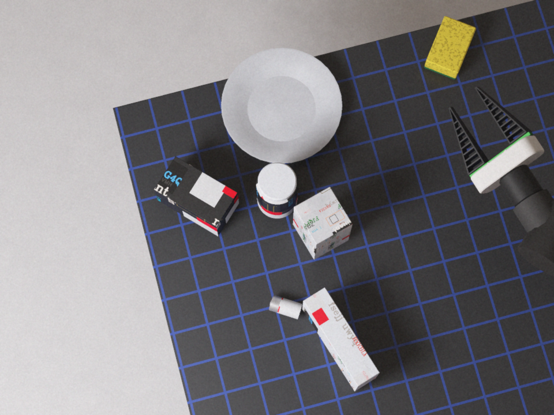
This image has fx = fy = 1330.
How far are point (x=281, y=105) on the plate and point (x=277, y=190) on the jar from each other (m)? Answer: 0.22
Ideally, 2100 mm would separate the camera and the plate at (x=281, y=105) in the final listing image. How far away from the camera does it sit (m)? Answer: 2.26
